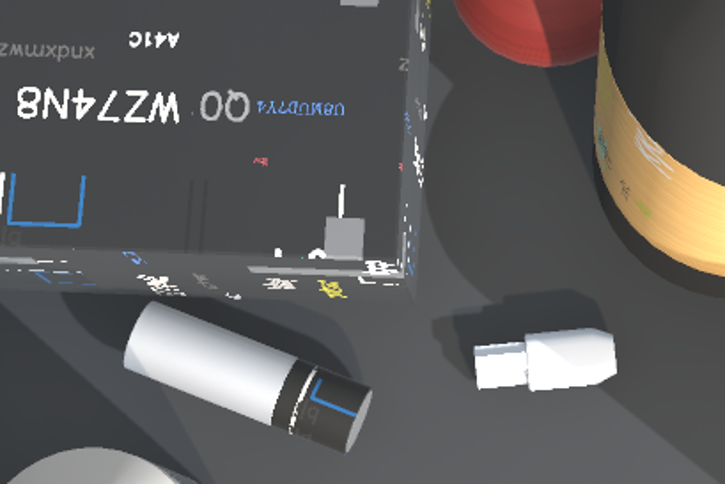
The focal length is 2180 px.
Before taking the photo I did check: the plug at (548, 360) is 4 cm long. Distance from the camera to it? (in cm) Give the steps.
True span ≈ 4.0 cm (from the question)
Edge pixels: (475, 367), (614, 353)
Span in pixels = sqrt((614 - 475)^2 + (367 - 353)^2) = 140 px
Distance = focal length * true span / span in pixels = 2180 * 4.0 / 140 = 62.3 cm
